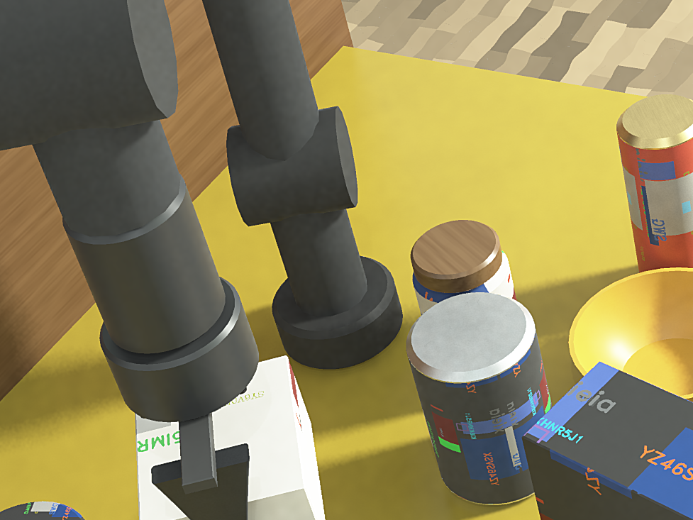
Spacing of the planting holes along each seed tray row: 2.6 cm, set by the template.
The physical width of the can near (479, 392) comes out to 7.2 cm.
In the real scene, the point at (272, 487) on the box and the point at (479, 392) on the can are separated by 25.6 cm, point to point.
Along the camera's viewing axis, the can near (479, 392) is 97.9 cm out.
